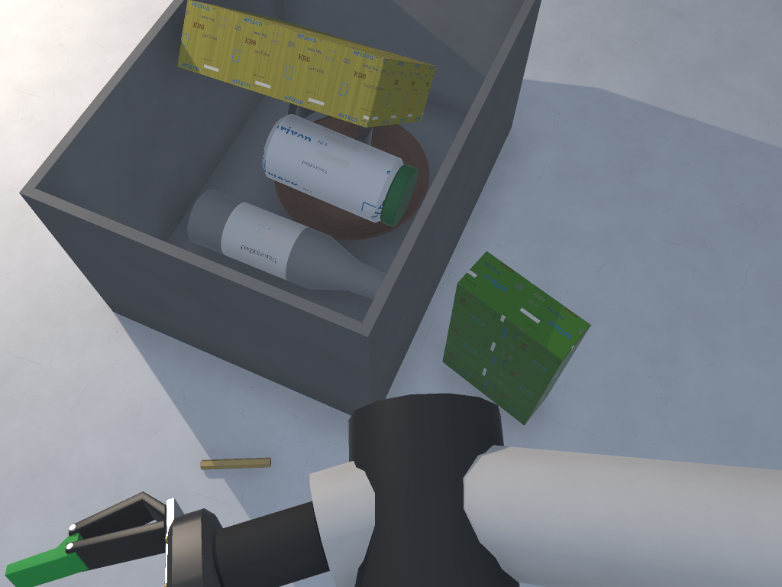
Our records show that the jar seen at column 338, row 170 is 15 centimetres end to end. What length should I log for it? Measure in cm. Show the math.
Real size: about 15.0 cm (given)
There's nothing to calculate: the length is 15.0 cm.
